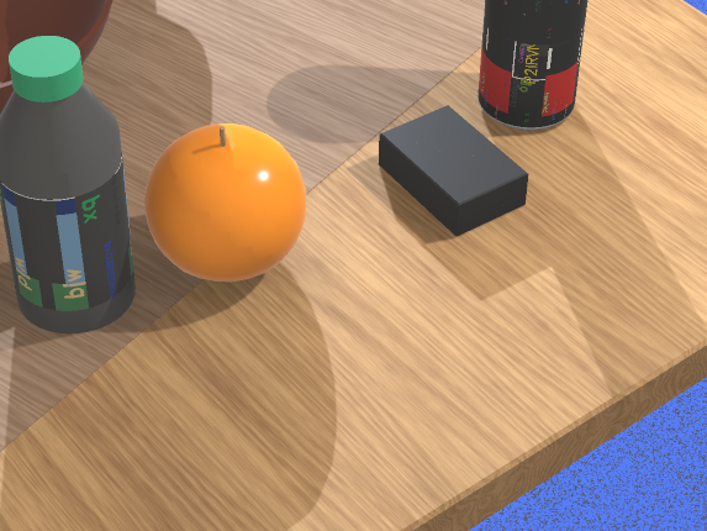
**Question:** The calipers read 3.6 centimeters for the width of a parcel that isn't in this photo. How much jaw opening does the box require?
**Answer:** 4.9 centimeters

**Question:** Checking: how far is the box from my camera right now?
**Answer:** 85.2 centimeters

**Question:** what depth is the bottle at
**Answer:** 73.3 centimeters

